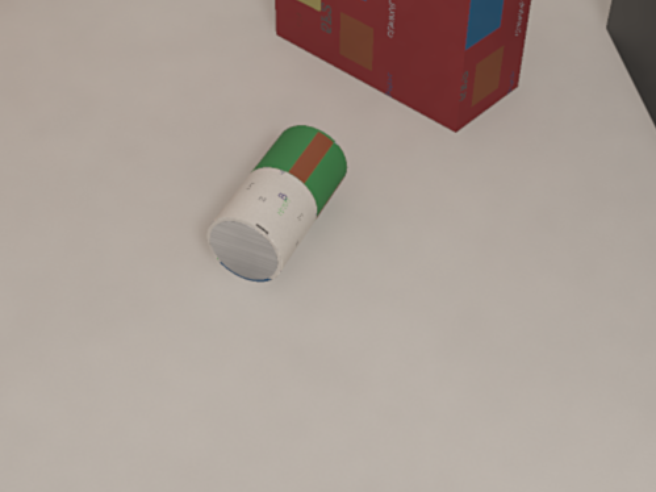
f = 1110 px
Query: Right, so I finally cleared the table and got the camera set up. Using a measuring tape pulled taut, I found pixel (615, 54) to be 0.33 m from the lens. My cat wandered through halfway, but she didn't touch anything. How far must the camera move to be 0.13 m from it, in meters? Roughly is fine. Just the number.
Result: 0.2
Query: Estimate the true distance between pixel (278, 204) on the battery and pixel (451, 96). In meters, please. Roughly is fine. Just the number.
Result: 0.07
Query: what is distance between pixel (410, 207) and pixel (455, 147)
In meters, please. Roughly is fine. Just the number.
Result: 0.03
